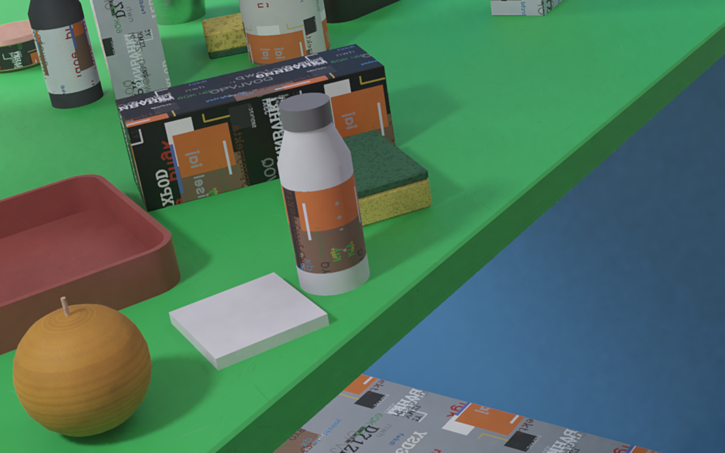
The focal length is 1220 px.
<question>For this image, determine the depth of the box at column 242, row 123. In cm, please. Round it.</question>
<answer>89 cm</answer>
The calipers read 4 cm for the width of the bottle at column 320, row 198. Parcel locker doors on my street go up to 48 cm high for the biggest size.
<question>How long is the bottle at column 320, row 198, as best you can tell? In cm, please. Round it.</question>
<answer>11 cm</answer>
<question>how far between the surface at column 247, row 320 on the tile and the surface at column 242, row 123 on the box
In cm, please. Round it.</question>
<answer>21 cm</answer>
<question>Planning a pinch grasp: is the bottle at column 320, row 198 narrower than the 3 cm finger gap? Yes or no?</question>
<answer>no</answer>
